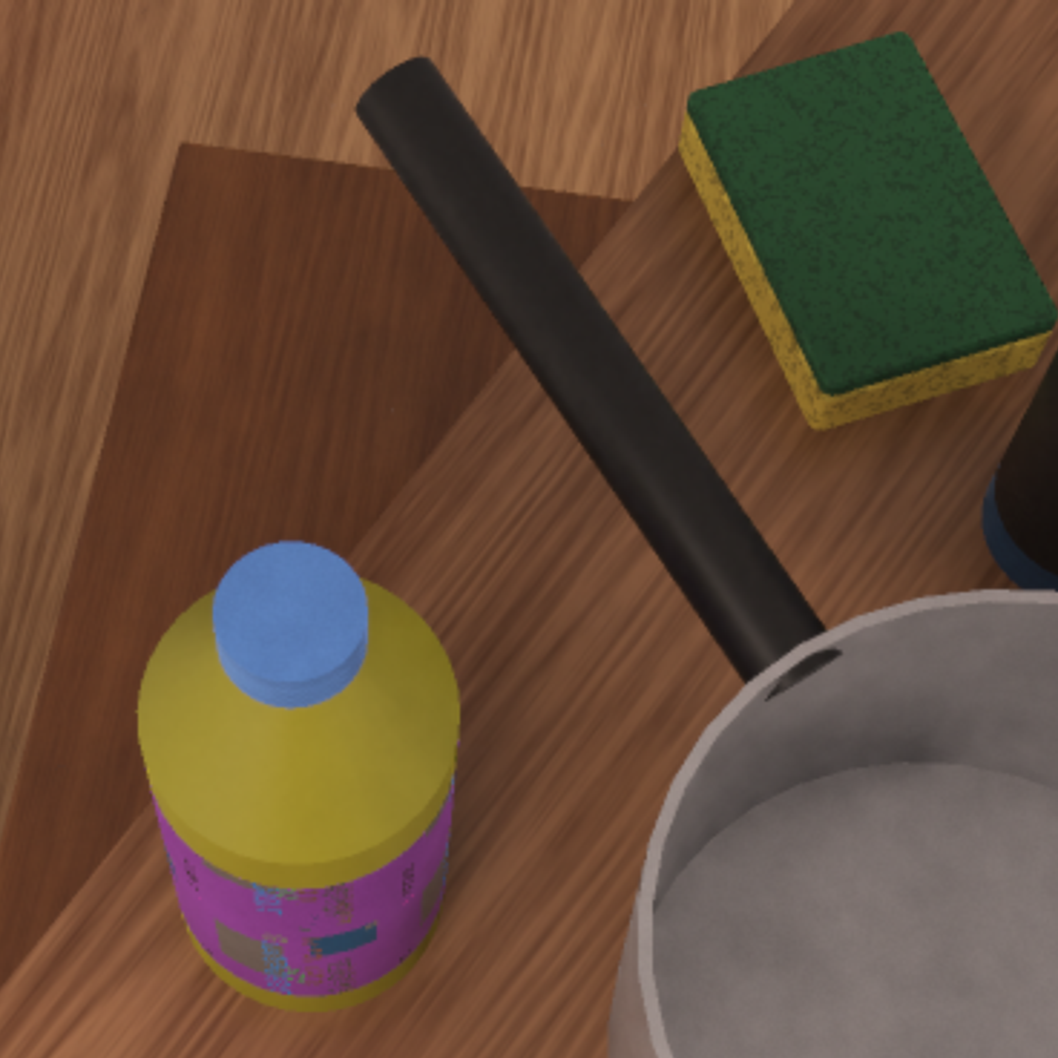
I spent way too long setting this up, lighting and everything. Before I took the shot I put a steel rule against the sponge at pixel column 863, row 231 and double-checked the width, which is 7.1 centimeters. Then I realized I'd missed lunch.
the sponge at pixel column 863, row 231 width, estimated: 7.1 centimeters.
